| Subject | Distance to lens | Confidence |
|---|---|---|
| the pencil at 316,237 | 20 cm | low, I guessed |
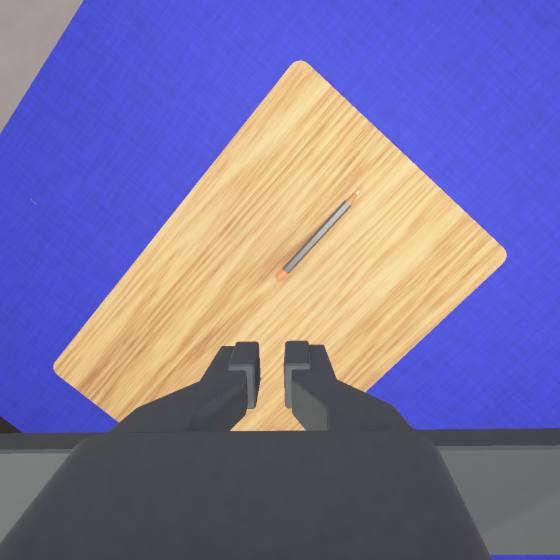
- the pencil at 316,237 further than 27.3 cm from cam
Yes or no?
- yes
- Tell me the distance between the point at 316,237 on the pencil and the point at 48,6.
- 62.6 cm
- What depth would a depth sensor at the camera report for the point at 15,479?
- 8.1 cm
